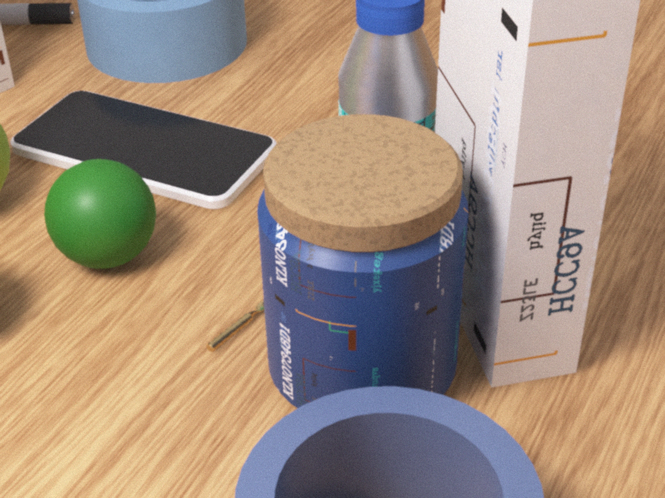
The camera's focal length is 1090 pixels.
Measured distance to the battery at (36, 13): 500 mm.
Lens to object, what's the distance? 500 mm
